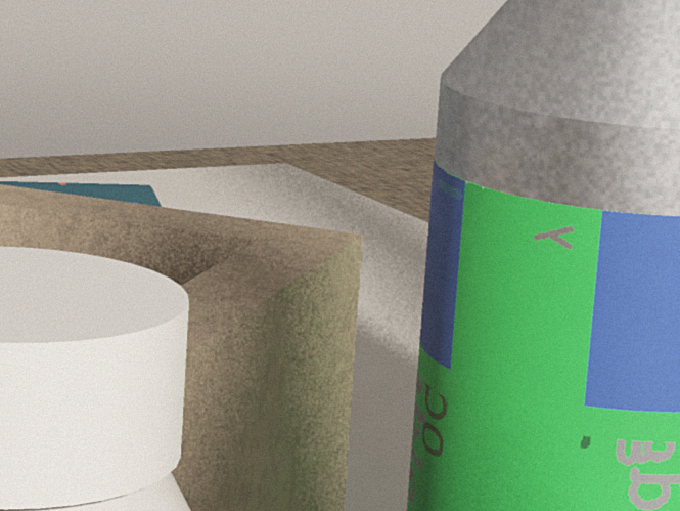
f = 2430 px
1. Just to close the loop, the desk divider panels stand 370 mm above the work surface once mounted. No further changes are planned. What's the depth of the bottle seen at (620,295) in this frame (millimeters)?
396
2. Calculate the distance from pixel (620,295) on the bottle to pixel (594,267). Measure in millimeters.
6
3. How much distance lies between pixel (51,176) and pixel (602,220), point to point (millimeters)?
422
